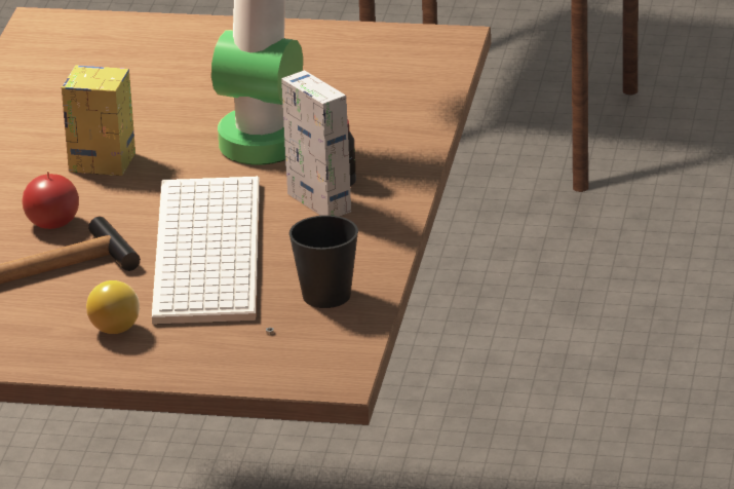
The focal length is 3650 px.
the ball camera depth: 451 cm.
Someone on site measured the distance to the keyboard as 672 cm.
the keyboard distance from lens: 672 cm.
